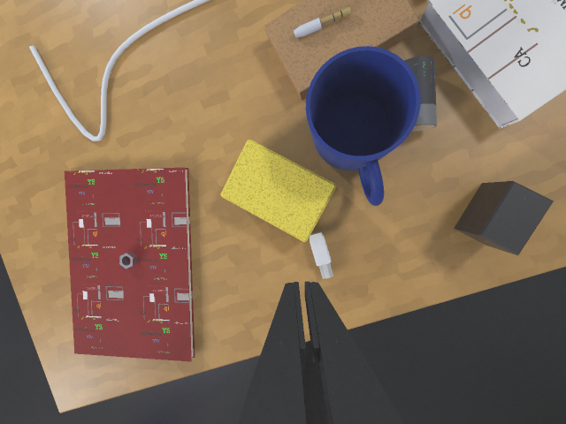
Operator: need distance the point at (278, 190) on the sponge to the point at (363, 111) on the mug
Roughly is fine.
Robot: 12 centimeters.
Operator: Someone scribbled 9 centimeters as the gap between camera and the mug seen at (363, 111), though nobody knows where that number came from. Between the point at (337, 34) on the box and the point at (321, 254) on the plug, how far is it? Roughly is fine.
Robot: 21 centimeters.
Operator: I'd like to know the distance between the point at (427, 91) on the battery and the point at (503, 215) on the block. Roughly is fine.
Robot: 13 centimeters.
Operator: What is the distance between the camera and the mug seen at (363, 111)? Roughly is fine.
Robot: 31 centimeters.
